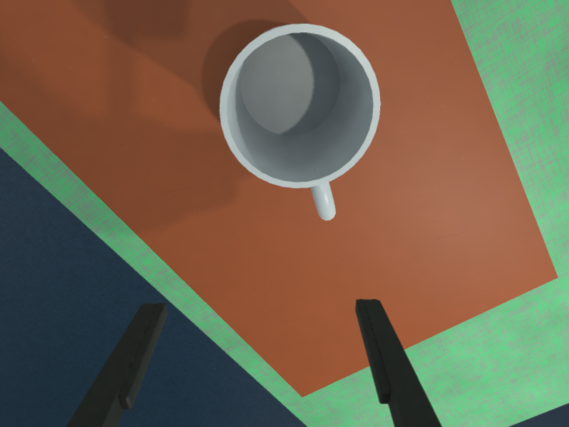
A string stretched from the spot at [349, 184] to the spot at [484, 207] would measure 10.8 centimetres.
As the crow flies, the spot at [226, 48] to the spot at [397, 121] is 12.1 centimetres.
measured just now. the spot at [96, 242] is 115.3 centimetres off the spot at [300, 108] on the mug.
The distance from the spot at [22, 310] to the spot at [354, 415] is 137.7 centimetres.
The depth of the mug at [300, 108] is 23.5 centimetres.
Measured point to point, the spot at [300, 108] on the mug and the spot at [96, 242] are 115.3 centimetres apart.
